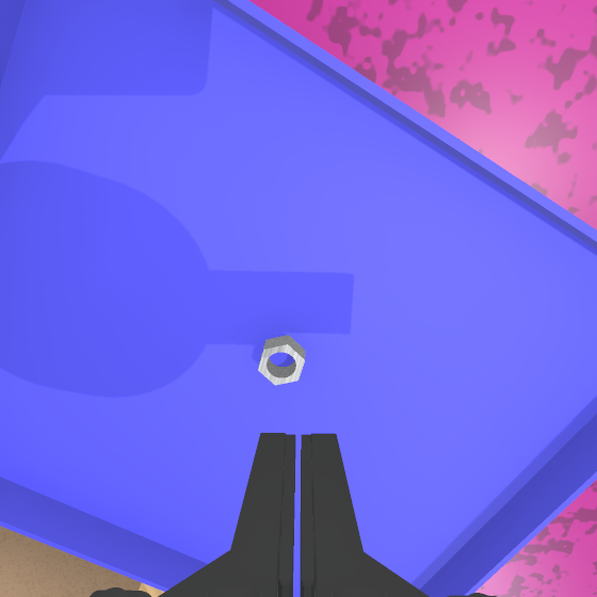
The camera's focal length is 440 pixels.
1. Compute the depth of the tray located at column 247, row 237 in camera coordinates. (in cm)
12.6cm
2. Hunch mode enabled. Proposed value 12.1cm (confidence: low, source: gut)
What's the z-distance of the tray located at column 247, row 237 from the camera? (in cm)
12.6cm
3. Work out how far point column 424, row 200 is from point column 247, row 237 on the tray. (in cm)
5cm
